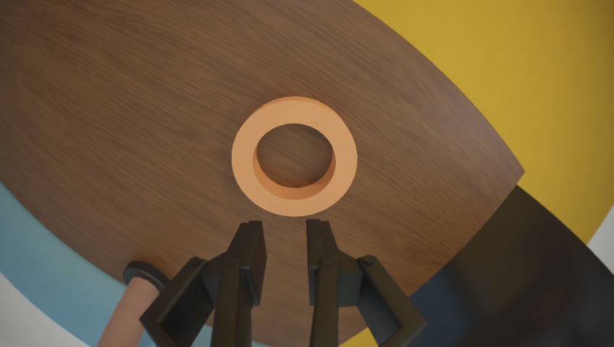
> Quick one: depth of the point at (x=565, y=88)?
104 centimeters.
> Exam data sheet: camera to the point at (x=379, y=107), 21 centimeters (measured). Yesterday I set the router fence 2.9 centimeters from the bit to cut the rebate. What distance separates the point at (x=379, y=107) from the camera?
21 centimeters.
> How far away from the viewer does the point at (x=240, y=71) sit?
19.4 centimeters.
